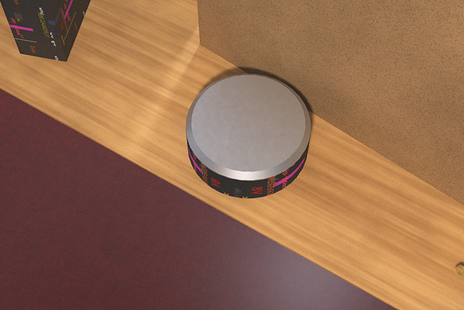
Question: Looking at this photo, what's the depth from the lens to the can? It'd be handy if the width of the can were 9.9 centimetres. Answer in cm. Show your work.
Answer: Actual size ≈ 8.3 cm
Edge pixels: (186, 136), (310, 136)
Size in pixels = 310 - 186 = 124 px
Focal length ≈ 810 px
Depth = focal length · actual size / size in pixels = 810 · 8.3 / 124 = 54.2 cm
